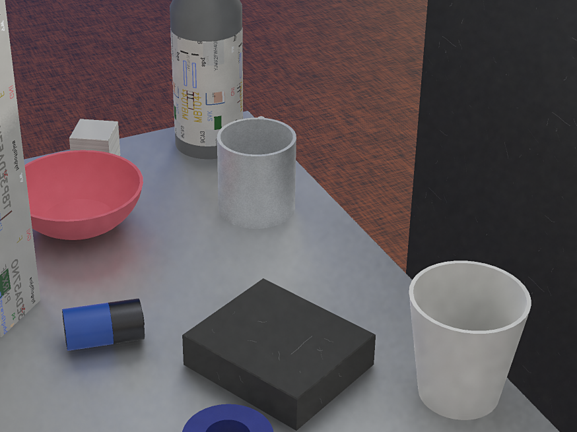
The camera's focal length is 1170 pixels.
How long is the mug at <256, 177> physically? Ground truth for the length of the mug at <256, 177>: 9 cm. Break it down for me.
True span ≈ 9.0 cm (from the question)
No estimate is needed, so the answer is 9.0 cm.
